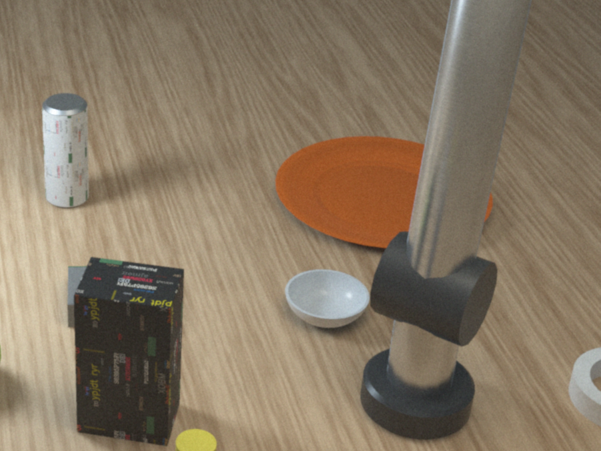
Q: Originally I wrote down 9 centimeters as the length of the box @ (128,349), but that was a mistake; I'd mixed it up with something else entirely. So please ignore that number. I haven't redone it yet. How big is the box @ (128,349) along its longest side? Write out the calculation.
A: Distance from the camera ≈ 120.0 cm
Opposite edges: (123, 439), (129, 261)
Size in pixels = √((129 − 123)² + (439 − 261)²) = 178 px
Focal length ≈ 1290 px
Real size = distance from the camera × size in pixels / focal length = 120.0 × 178 / 1290 = 16.6 cm
